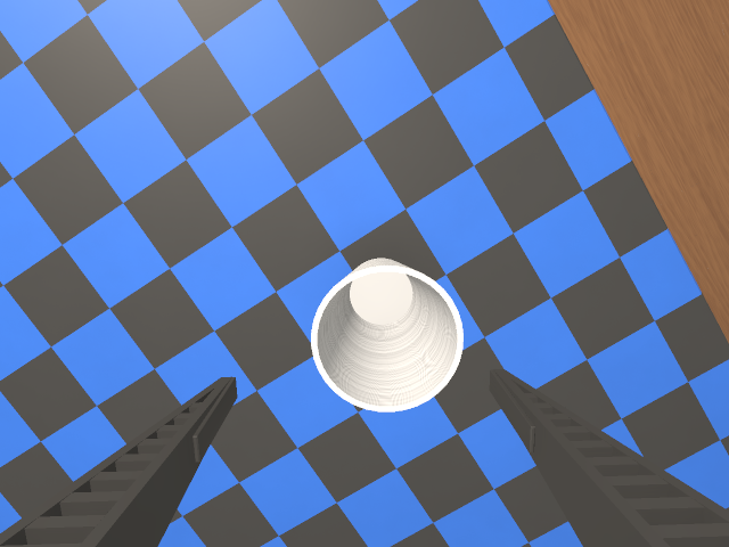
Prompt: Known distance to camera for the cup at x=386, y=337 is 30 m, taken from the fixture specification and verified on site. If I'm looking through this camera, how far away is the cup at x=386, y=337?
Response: I think there's been a mix-up: it looks like 30 cm, not 30 m.

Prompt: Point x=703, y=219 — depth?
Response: Looks like 106.4 cm.

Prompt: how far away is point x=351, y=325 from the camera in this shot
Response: The camera is 29.5 cm from point x=351, y=325.

